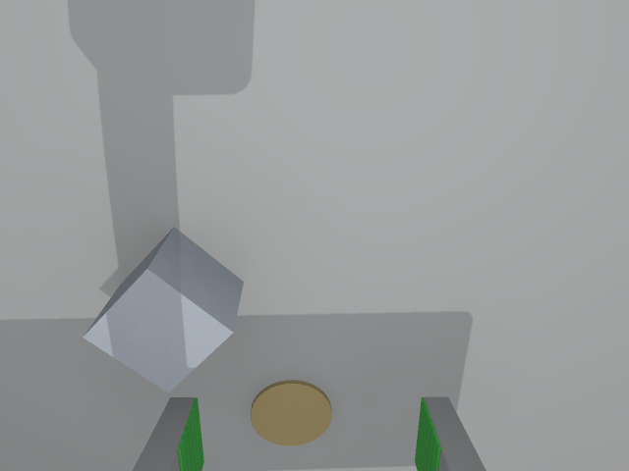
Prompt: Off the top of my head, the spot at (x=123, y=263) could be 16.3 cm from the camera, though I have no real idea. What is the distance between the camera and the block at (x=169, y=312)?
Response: Depth: 10.1 cm.

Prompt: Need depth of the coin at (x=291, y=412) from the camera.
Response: 14.2 cm or so.

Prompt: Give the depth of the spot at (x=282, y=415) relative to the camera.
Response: 14.3 cm.

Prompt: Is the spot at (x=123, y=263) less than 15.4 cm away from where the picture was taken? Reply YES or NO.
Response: YES

